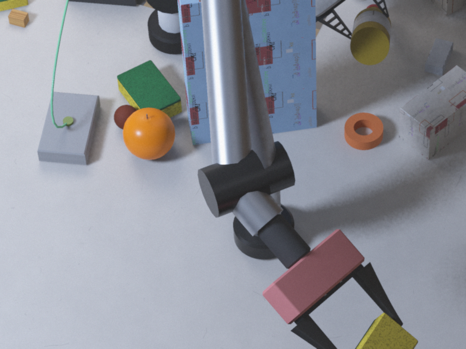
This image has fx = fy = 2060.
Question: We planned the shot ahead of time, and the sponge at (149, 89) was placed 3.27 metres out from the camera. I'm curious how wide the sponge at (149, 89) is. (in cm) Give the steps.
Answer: Distance from the camera = 327.0 cm (given)
Opposite edges: (133, 106), (166, 80)
Span in pixels = √((166 - 133)² + (106 - 80)²) = 42 px
Actual span = distance from the camera × span in pixels / focal length = 327.0 × 42 / 2060 = 6.7 cm
